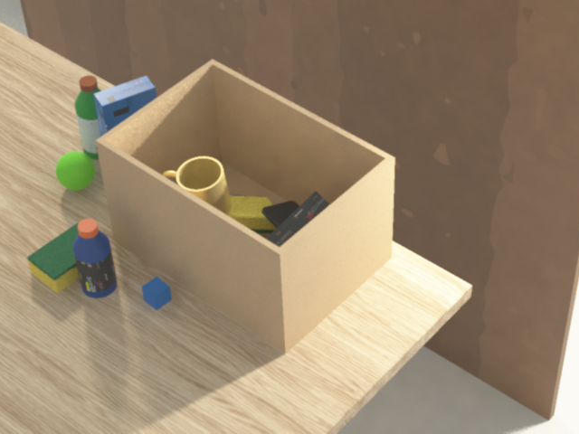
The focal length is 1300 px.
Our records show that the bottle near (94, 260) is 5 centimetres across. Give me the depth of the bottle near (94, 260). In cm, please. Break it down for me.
Real size: about 5.0 cm, as given
Edge pixels: (76, 261), (112, 254)
Size in pixels = sqrt((112 - 76)^2 + (261 - 254)^2) = 37 px
Distance = focal length * real size / size in pixels = 1300 * 5.0 / 37 = 175.7 cm
